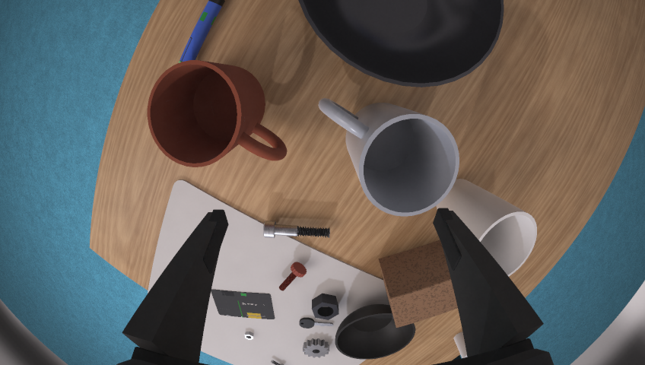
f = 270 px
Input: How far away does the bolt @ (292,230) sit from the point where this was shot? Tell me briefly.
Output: The camera is 275 mm from the bolt @ (292,230).
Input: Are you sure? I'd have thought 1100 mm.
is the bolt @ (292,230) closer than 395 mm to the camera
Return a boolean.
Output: true
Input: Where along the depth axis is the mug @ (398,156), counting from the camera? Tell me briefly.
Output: I'd estimate 260 mm.
